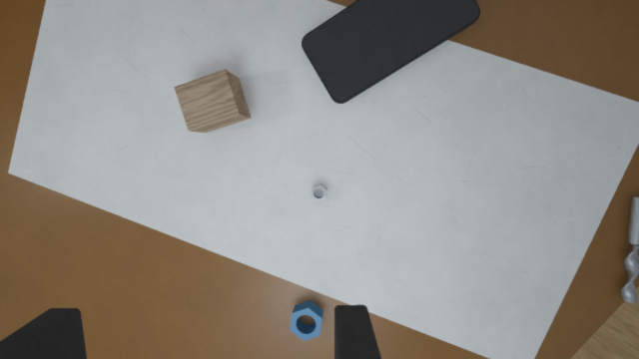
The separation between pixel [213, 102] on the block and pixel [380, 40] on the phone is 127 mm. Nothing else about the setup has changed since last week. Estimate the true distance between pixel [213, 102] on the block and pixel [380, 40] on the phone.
127 mm
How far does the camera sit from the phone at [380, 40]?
225 mm
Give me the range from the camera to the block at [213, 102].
219 mm
